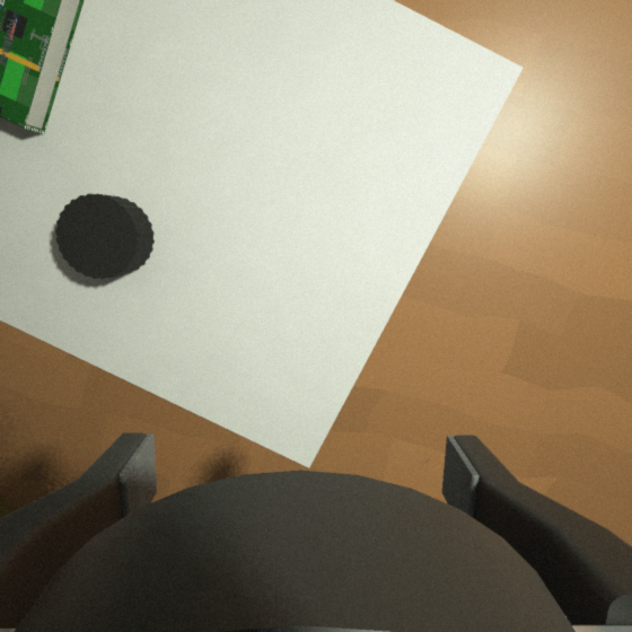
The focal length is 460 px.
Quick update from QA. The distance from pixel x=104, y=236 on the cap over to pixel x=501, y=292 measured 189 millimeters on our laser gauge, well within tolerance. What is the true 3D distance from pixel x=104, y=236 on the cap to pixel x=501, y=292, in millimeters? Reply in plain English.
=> It comes to 189 millimeters.
